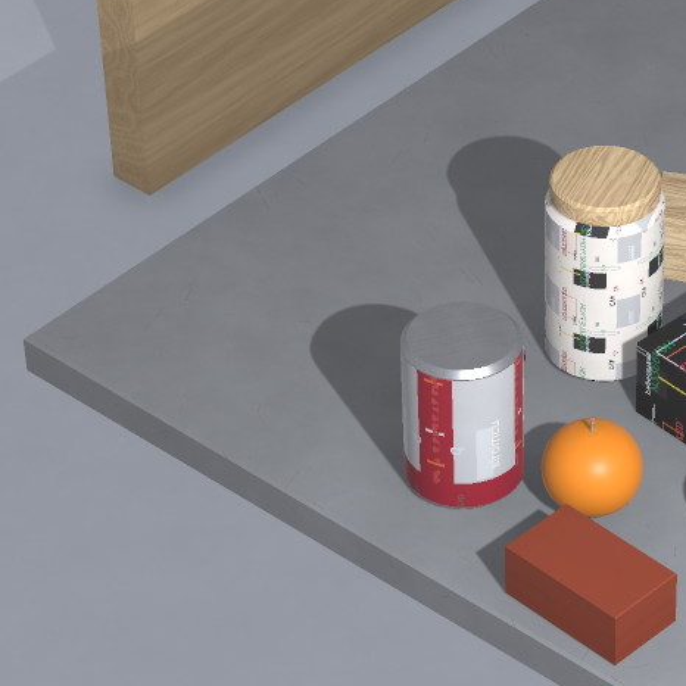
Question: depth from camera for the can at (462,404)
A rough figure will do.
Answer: 2.1 meters

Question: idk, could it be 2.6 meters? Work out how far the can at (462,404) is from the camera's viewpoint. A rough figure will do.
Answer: 2.1 meters

